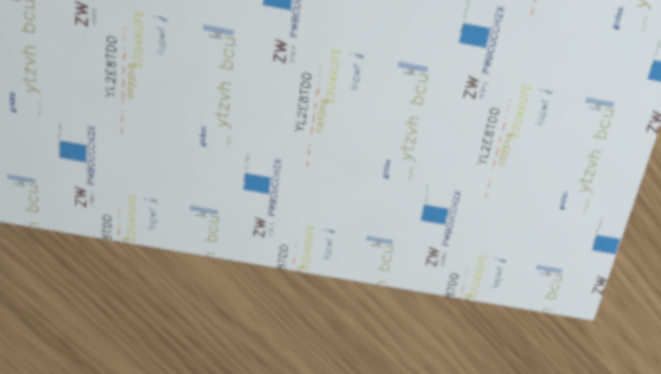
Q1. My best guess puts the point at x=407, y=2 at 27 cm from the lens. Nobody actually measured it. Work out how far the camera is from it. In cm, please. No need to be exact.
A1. 22 cm.

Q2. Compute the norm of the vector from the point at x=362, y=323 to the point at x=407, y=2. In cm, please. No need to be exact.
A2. Straight line: 11 cm.

